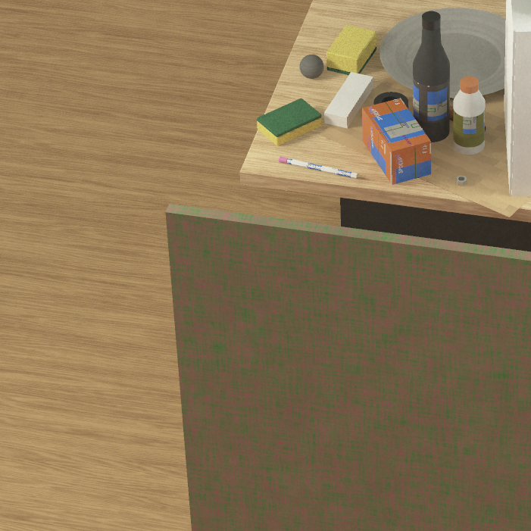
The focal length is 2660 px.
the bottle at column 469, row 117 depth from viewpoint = 4.29 m
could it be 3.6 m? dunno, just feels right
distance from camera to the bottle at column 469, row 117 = 4.29 m
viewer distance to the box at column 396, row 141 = 4.25 m
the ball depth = 4.47 m
